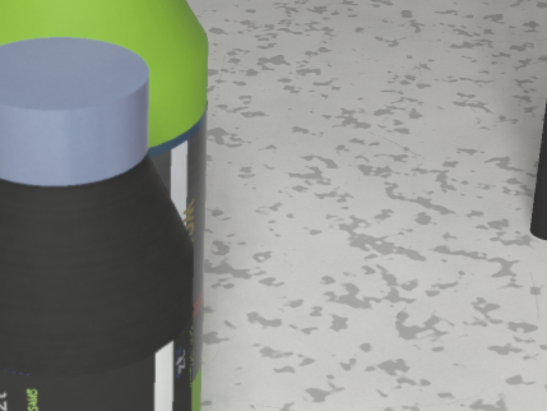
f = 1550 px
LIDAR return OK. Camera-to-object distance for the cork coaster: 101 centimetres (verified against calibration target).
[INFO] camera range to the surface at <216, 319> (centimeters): 38
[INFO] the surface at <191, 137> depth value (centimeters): 30
